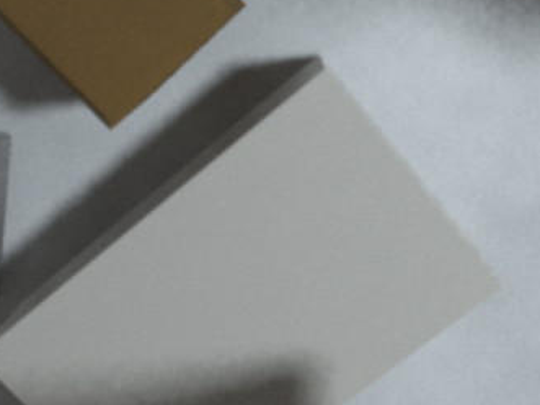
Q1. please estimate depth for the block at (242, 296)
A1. Around 0.149 metres

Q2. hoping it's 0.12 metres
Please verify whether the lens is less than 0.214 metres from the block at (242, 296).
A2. Yes

